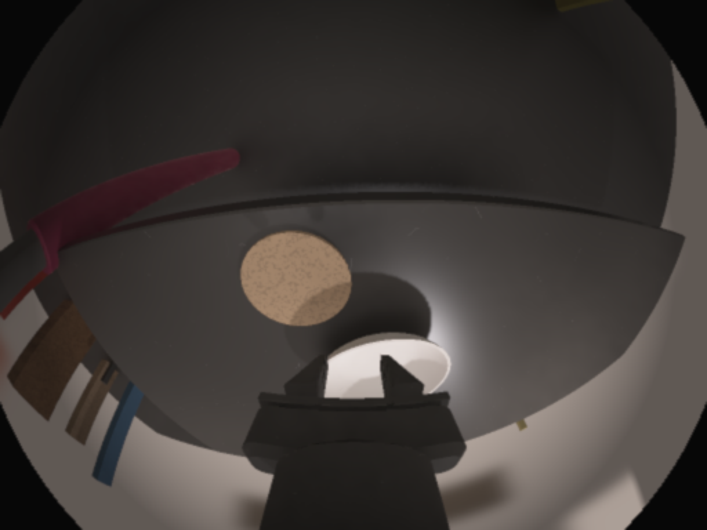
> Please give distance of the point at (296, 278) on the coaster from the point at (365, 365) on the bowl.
13 cm
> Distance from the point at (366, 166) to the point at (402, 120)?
24.3 cm
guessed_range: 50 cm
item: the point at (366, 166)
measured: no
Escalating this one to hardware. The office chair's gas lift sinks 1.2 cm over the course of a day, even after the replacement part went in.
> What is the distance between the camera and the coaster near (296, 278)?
17.7 cm
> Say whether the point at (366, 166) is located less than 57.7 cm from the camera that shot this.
No
